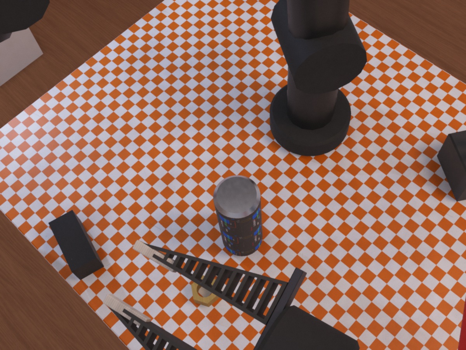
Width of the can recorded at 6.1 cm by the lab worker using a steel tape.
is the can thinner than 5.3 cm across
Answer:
No
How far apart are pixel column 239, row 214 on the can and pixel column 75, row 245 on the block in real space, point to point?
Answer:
About 28.6 cm
